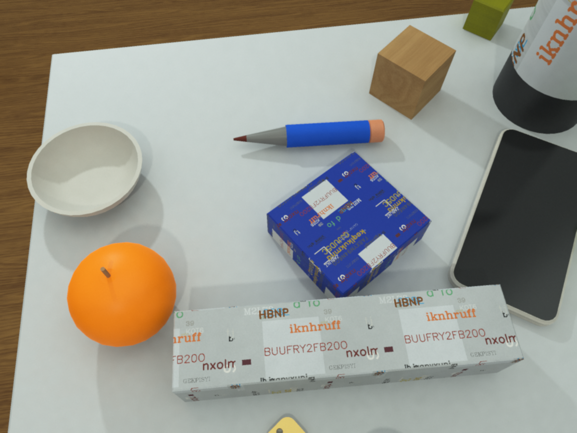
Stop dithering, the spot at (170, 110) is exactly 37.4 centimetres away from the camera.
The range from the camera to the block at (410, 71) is 34 centimetres.
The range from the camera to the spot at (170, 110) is 37.4 centimetres.
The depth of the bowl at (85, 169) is 34.2 centimetres.
